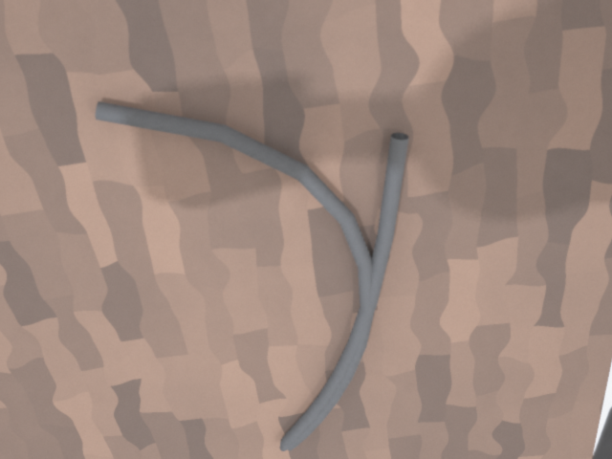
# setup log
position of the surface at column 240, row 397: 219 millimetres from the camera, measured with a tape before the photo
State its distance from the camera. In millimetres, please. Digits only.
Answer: 219
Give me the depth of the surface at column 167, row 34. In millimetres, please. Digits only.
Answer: 151
